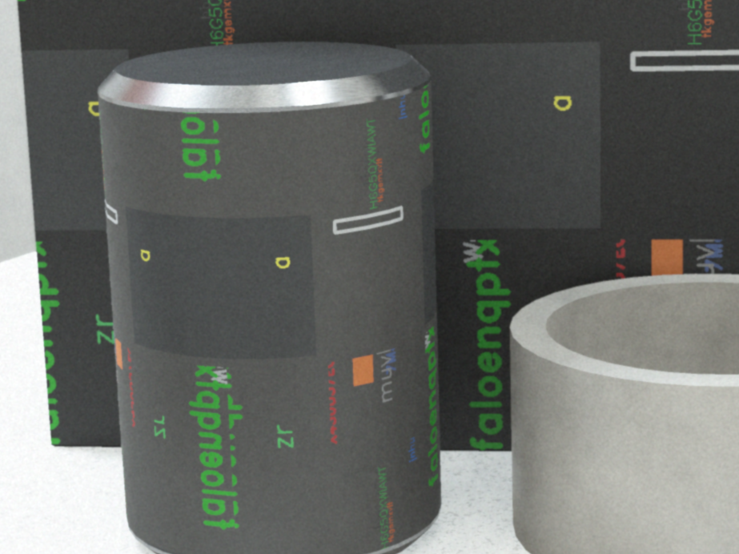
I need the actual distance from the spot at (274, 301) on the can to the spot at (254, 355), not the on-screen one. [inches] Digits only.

0.5

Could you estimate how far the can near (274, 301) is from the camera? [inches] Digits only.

16.4

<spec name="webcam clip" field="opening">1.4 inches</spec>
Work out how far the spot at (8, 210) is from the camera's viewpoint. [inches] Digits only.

113.7

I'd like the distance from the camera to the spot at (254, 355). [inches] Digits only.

16.5

